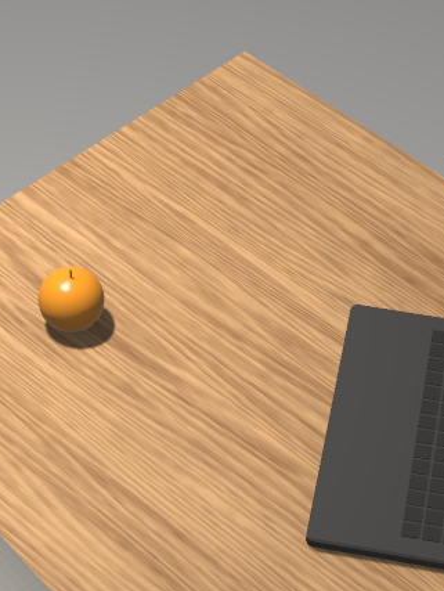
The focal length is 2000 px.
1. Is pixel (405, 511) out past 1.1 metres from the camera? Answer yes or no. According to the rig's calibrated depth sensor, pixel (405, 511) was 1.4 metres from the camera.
Yes
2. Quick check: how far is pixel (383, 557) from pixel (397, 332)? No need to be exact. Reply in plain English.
Straight line: 0.2 metres.
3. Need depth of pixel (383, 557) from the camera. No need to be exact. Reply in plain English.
That's 1.4 metres.
